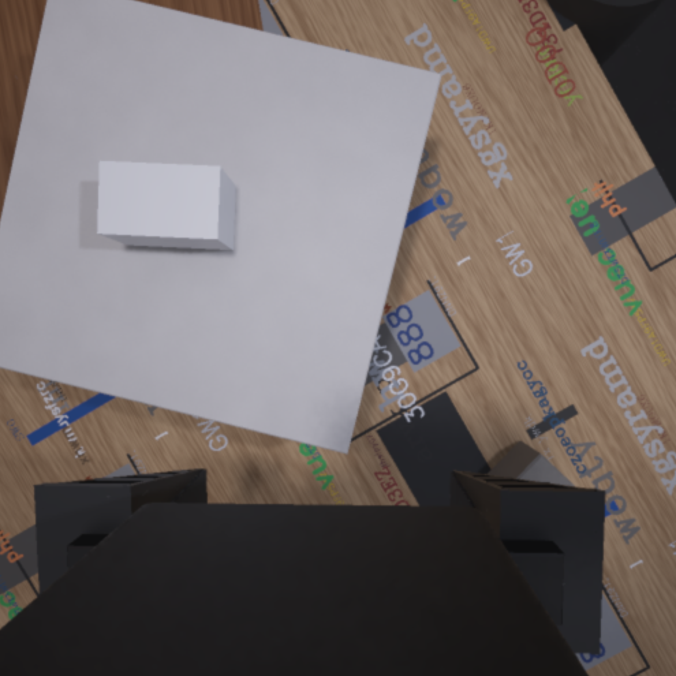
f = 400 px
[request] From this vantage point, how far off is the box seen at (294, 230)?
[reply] 189 mm
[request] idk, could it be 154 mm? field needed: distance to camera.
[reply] 189 mm
